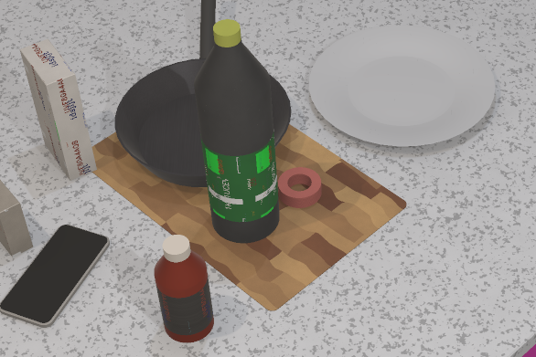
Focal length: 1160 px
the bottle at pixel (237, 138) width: 0.09 m
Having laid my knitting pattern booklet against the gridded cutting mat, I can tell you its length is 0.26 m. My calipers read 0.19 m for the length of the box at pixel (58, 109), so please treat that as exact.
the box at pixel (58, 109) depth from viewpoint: 1.49 m
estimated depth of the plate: 1.71 m
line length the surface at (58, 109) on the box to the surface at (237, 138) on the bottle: 0.28 m
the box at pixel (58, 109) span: 0.19 m
